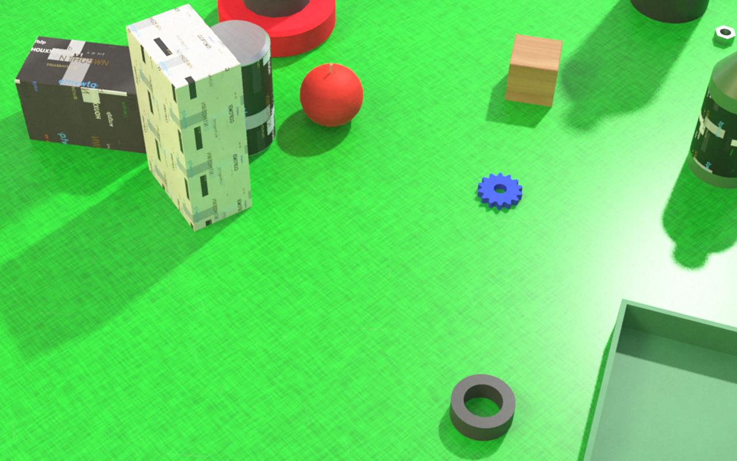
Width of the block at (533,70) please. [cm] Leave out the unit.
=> 4.9
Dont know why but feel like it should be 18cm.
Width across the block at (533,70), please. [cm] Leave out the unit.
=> 4.9
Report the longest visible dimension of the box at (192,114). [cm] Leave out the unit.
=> 19.9
